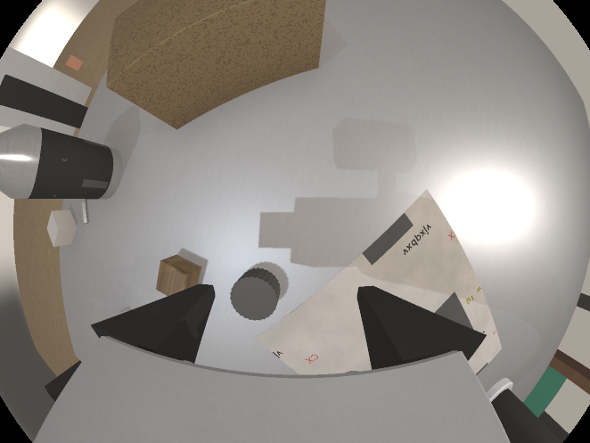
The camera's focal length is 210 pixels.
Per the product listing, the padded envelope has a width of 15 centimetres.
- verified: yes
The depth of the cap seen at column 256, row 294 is 15 centimetres.
